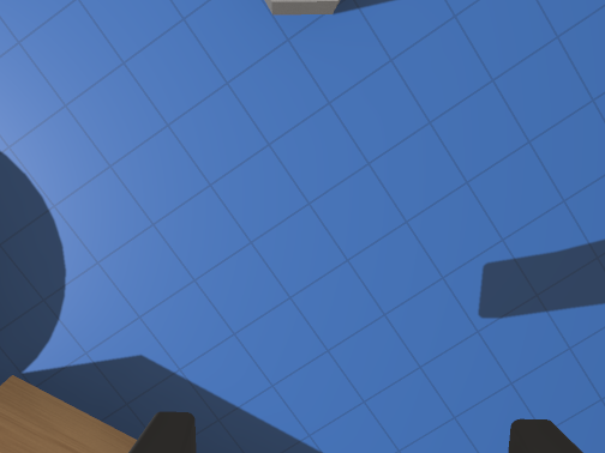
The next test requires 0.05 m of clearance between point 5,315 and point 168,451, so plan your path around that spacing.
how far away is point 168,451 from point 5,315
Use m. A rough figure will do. 0.11 m.
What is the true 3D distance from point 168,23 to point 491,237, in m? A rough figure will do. 0.13 m.
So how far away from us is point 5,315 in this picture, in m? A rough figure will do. 0.18 m.
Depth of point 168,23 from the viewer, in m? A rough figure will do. 0.16 m.
